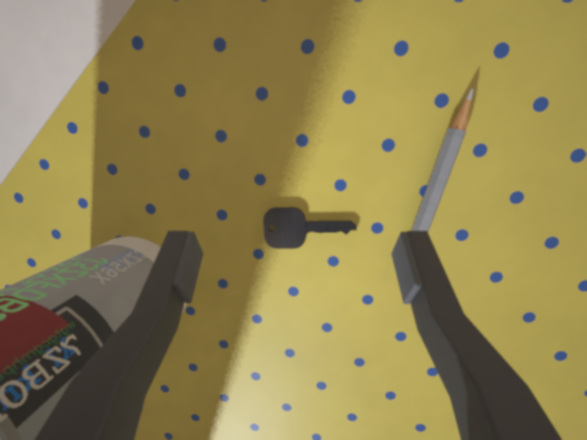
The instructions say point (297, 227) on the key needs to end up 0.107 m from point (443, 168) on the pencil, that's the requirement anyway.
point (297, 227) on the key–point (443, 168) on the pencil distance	0.079 m
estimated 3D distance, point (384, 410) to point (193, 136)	0.206 m
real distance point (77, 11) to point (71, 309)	0.149 m
